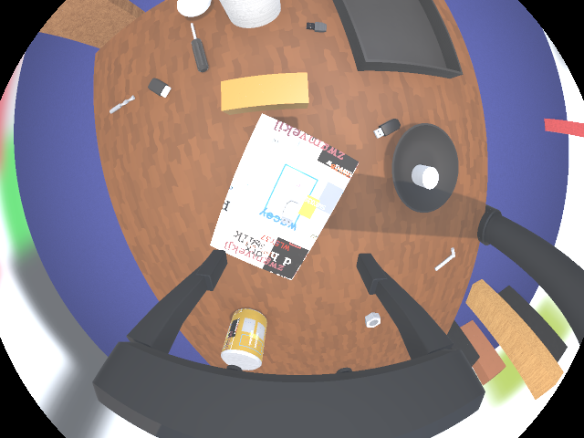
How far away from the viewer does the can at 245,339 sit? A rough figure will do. 29 cm
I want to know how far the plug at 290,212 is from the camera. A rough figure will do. 25 cm
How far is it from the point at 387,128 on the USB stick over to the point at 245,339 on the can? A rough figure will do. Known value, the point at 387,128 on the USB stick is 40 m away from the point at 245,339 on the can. 40 m can't be right. It looks like about 40 cm.
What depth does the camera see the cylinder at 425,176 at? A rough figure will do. 24 cm
